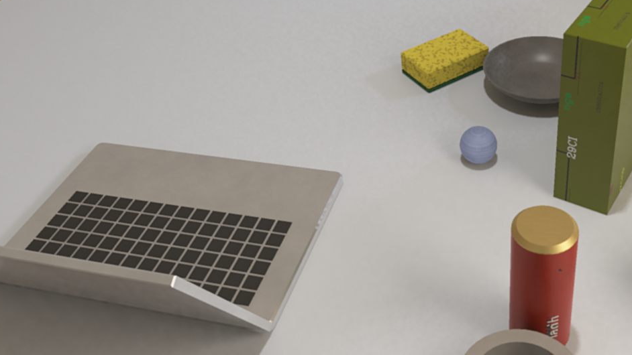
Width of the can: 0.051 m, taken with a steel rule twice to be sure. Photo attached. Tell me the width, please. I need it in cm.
The answer is 5.1 centimeters.
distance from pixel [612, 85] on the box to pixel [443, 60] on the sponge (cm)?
I get 32.8 centimeters.
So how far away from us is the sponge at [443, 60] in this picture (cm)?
It's 100.2 centimeters away.
